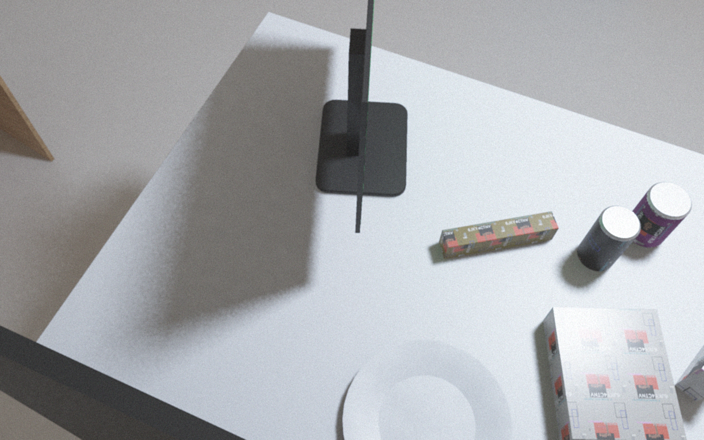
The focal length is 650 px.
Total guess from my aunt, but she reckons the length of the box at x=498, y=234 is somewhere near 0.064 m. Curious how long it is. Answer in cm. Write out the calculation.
Depth ≈ 113.4 cm
Endpoints: (440, 245), (557, 224)
Size in the image = √((557 − 440)² + (245 − 224)²) = 119 px
Real size = depth × size in the image / focal length = 113.4 × 119 / 650 = 20.8 cm
